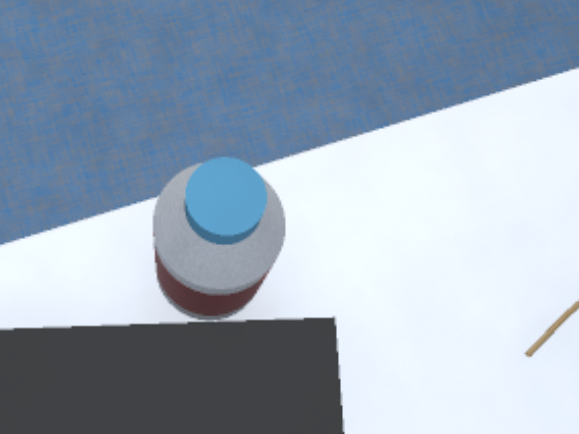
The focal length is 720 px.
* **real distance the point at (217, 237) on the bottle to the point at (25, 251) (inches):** 5.7
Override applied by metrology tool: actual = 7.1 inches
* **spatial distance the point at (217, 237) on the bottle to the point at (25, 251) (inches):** 7.1
